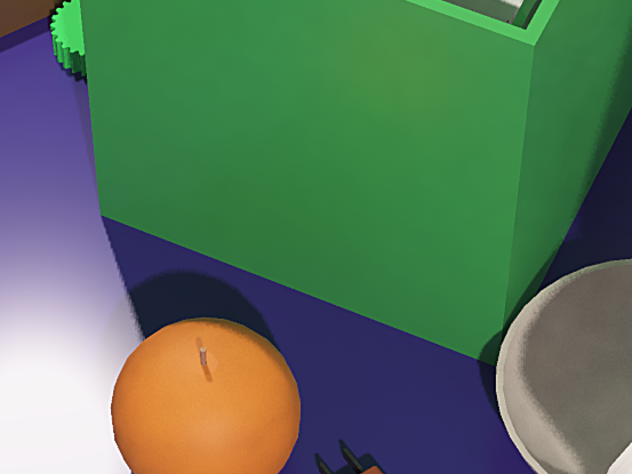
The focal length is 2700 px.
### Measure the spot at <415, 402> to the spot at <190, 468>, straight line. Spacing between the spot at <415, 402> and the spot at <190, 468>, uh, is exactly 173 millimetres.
173 millimetres

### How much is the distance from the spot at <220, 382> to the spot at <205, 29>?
about 196 millimetres

